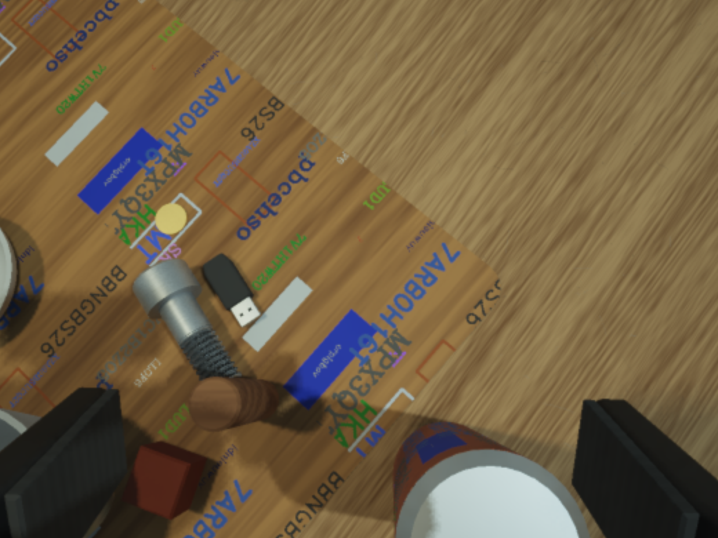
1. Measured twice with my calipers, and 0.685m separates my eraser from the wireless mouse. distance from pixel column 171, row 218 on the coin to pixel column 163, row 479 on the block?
0.141m
